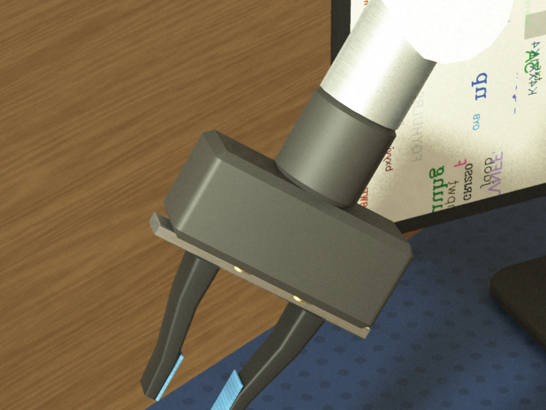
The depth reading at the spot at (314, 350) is 160.3 cm.
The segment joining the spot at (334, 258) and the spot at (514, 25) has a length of 40.3 cm.
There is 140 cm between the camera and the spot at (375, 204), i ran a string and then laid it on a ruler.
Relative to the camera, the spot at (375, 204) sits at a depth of 140 cm.
